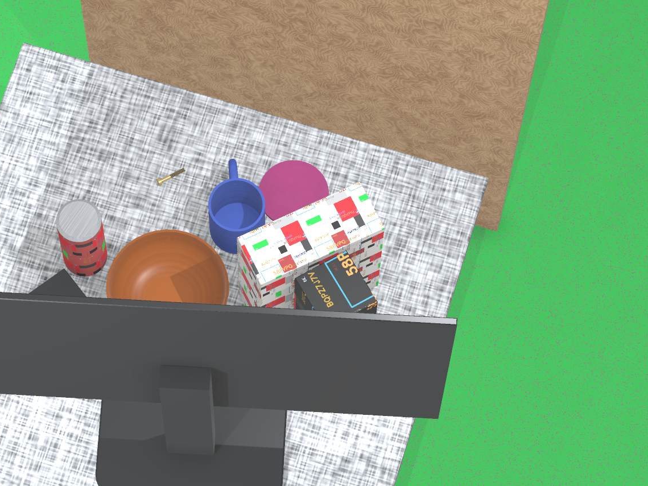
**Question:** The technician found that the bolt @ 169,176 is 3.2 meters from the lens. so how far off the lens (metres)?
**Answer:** 3.2 meters

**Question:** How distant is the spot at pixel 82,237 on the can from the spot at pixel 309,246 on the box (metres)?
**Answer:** ~0.25 meters

